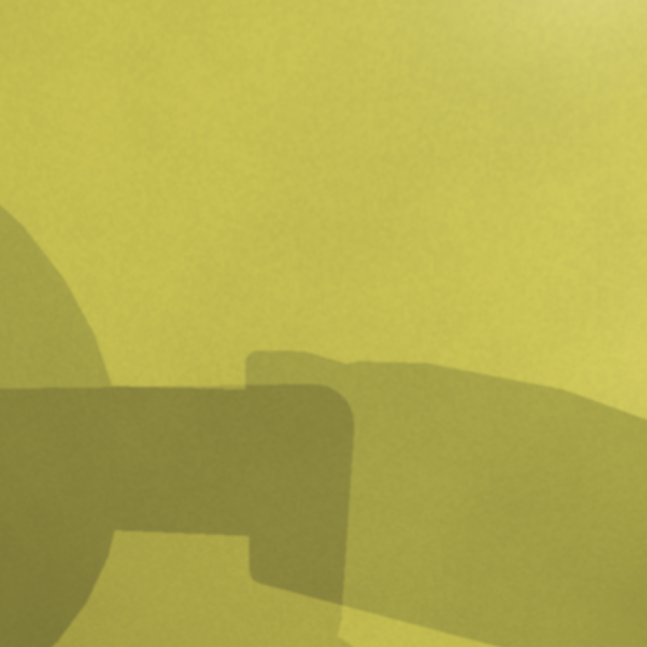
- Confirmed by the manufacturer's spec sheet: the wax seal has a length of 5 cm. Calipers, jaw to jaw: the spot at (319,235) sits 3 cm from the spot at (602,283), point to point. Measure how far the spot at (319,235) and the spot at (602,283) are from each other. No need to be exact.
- 3 cm
